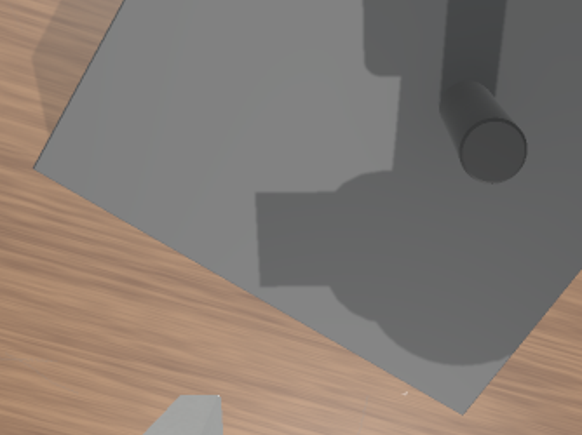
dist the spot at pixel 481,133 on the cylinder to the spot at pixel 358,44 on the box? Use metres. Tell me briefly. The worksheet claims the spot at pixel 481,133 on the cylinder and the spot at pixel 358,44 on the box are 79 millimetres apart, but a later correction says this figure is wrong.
Straight line: 0.072 m.

